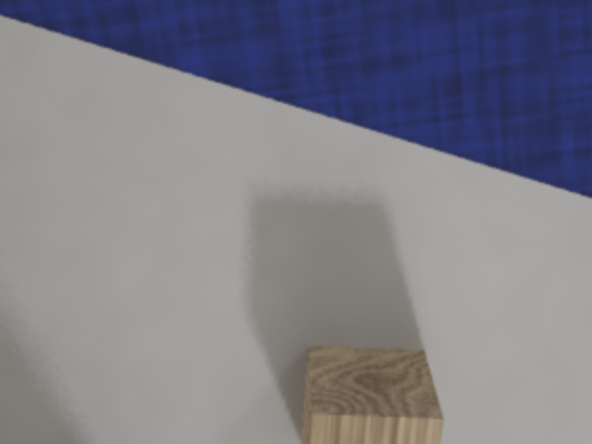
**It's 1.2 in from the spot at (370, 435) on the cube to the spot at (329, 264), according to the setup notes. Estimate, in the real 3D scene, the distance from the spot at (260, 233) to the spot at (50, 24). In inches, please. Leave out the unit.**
1.9

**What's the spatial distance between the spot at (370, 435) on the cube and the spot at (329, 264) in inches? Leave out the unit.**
1.2

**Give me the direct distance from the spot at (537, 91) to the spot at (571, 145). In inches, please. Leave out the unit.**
0.5

